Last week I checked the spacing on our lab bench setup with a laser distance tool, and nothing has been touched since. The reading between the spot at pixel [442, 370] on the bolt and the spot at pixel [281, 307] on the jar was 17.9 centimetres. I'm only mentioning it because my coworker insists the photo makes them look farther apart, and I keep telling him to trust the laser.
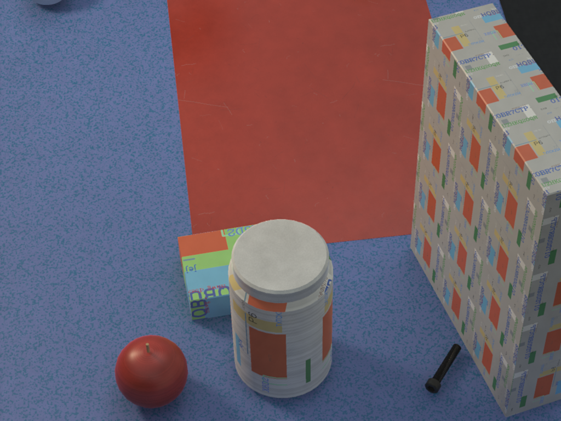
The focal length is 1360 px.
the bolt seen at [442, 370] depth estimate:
115.2 centimetres
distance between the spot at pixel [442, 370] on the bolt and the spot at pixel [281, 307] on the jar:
17.9 centimetres
